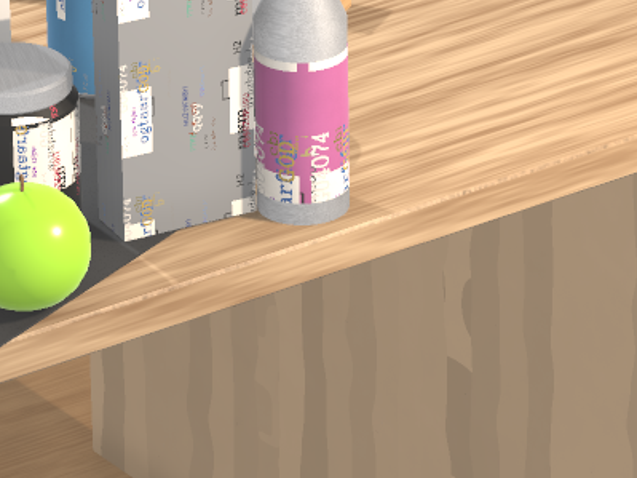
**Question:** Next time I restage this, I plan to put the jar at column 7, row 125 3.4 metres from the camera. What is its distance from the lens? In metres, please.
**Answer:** 3.74

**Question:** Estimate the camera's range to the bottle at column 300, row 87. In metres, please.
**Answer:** 3.78

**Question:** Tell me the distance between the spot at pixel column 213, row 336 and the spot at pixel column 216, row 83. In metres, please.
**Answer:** 1.09

